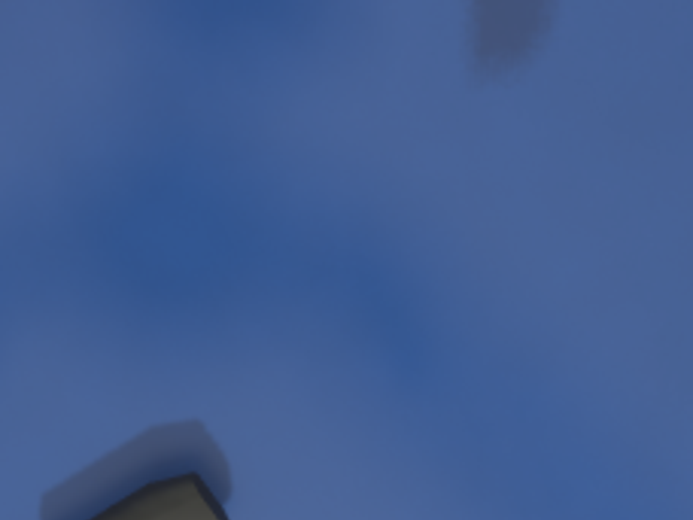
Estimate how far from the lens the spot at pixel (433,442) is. Approx. 14.8 cm.
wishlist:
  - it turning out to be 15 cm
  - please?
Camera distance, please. Approx. 14.8 cm.
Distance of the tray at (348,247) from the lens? Approx. 14 cm.
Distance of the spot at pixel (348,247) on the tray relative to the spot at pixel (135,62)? Approx. 3.7 cm.
